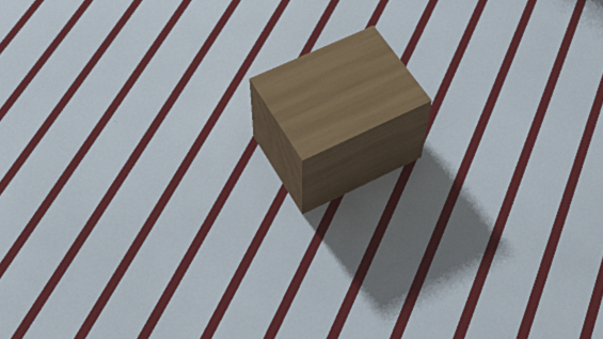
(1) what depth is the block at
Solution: Approx. 23.3 centimetres.
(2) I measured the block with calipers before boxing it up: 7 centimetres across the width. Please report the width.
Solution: 7 centimetres.
